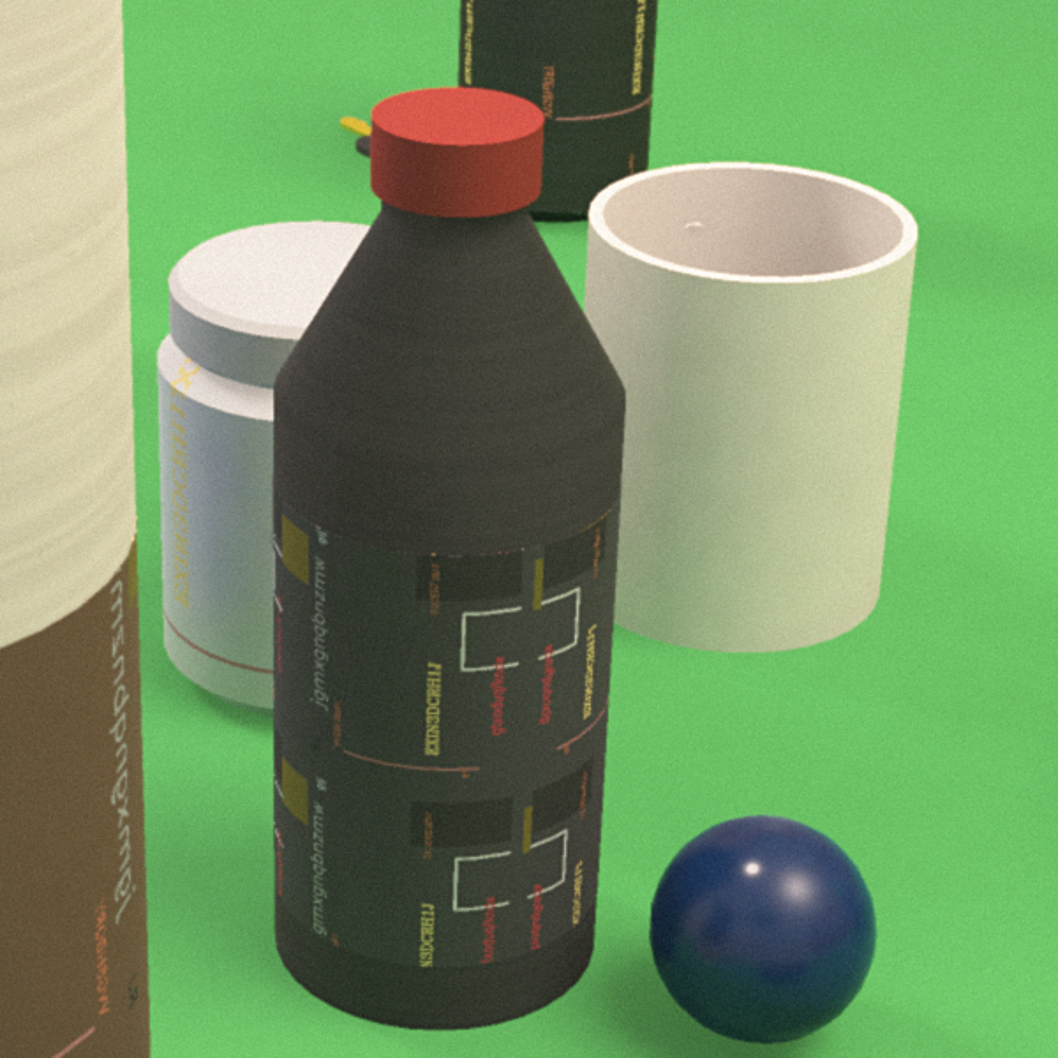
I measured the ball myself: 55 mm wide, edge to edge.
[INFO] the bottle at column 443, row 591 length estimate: 235 mm.
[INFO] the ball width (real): 55 mm.
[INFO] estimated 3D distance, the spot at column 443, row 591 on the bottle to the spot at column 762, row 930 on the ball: 115 mm.
